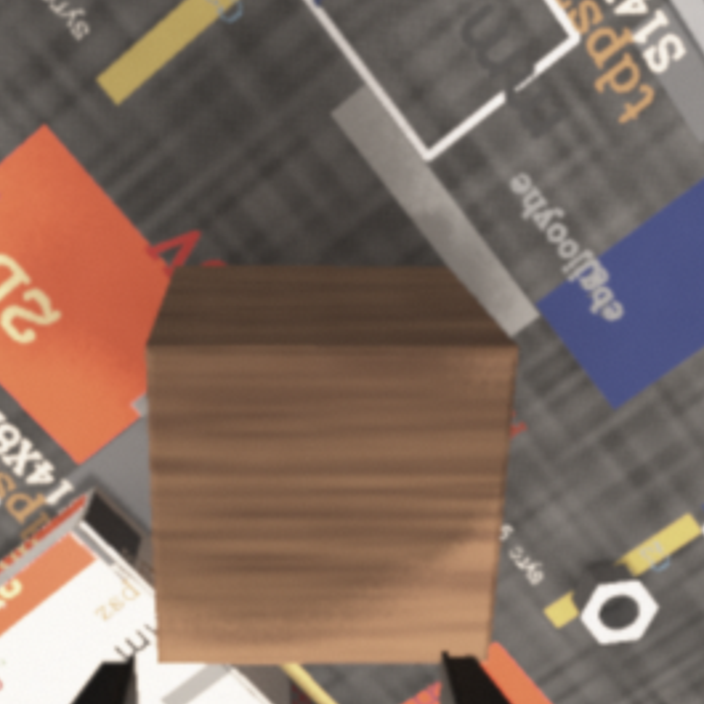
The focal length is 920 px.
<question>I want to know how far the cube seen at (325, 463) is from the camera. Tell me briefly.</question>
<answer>Around 0.152 metres.</answer>
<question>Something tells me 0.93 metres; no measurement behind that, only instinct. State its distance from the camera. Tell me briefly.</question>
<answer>Around 0.152 metres.</answer>
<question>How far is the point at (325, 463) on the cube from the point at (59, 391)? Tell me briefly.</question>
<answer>0.082 metres or so.</answer>
